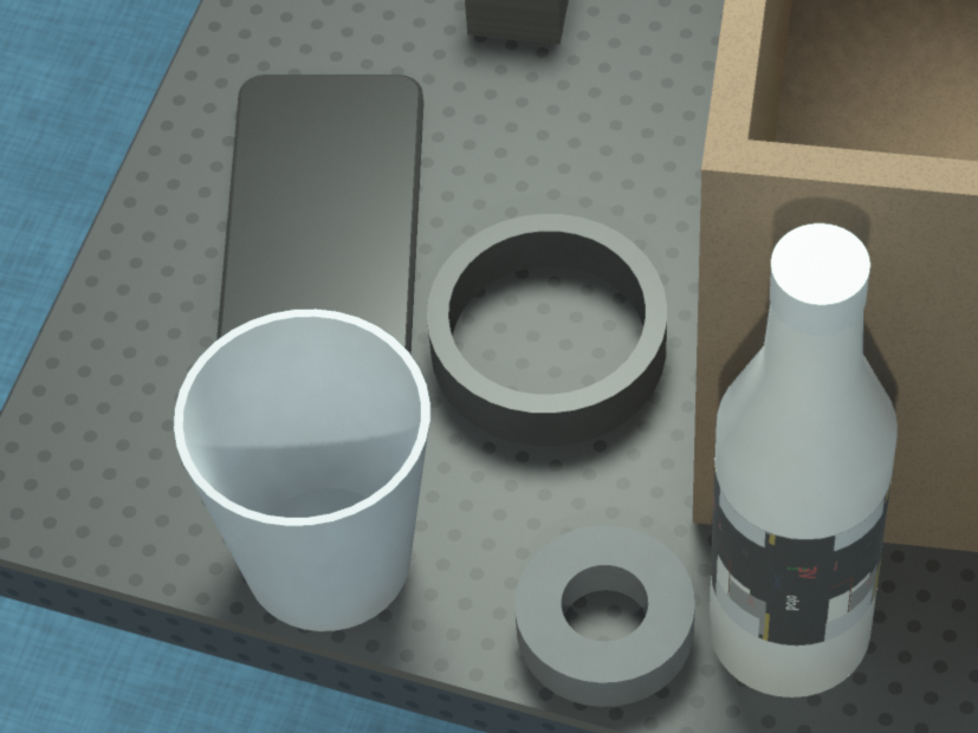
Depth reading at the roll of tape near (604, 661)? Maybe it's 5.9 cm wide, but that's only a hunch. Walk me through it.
Real span: about 6.6 cm
Endpoints: (515, 621), (695, 610)
Apparent span = sqrt((695 - 515)^2 + (621 - 610)^2) = 180 px
Focal length: about 3110 px
Depth = focal length * real span / apparent span = 3110 * 6.6 / 180 = 114.0 cm
